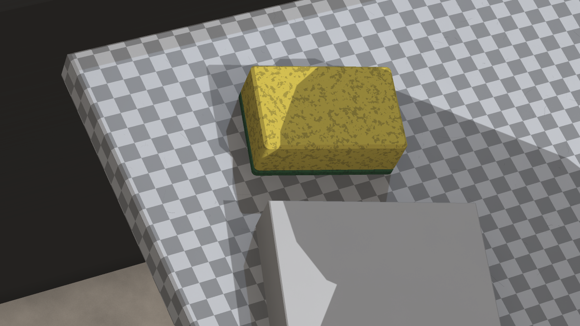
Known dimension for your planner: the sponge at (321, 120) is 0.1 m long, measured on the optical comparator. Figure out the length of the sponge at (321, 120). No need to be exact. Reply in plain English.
It's 0.1 m long.
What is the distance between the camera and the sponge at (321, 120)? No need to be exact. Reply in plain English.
The depth is 1.2 m.
